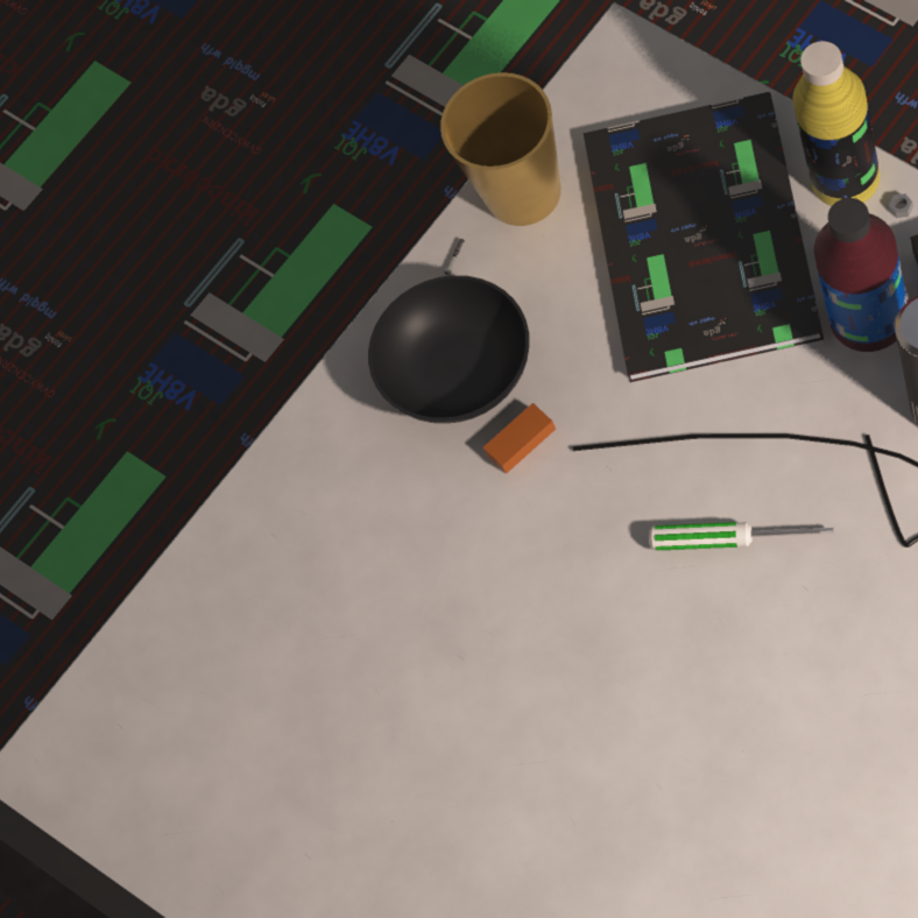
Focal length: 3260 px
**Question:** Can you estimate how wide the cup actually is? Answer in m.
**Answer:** Approx. 0.12 meters

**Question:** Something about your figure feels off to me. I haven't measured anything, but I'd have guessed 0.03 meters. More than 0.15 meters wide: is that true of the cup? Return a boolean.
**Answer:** False

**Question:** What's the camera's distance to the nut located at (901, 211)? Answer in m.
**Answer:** Approx. 2.51 meters

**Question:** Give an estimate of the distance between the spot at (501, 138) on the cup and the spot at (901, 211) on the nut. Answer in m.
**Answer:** Approx. 0.32 meters

